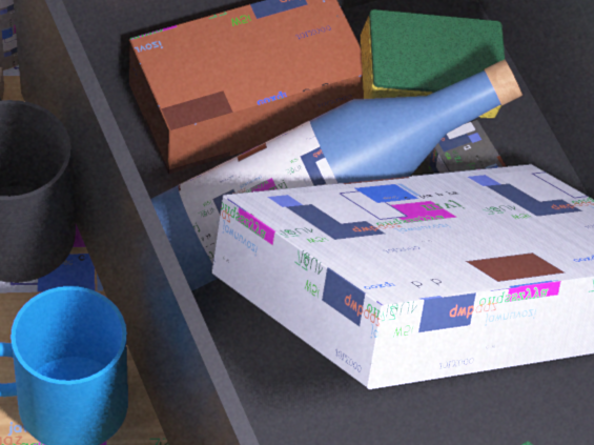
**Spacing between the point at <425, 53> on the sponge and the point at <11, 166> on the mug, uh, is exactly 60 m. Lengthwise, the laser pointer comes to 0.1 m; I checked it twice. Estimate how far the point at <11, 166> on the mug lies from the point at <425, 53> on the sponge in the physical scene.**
I think there's been a mix-up: it looks like 0.33 m, not 60 m.

